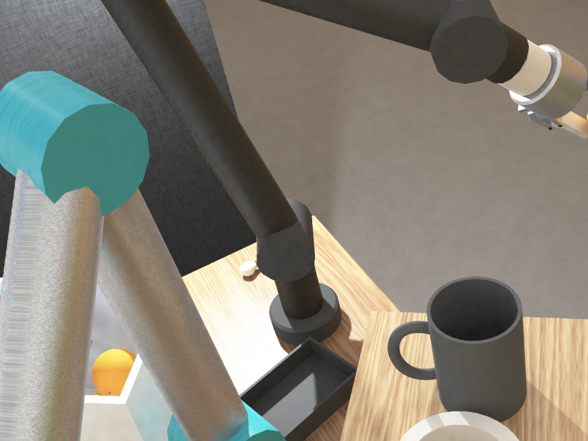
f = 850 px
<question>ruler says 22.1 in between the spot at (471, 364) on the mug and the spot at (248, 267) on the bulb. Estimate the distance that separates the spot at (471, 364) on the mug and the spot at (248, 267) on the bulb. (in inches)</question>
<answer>It comes to 22.1 in.</answer>
